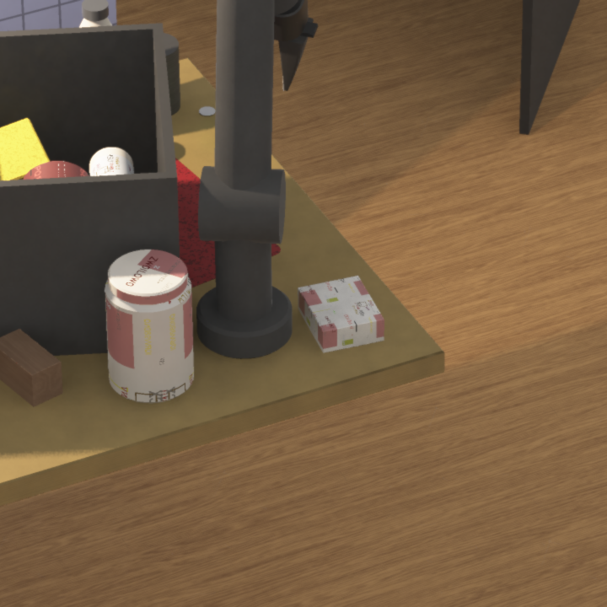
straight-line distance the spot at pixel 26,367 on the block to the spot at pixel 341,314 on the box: 35 centimeters
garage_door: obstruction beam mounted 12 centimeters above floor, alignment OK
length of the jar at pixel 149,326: 16 centimeters
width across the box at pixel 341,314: 8 centimeters
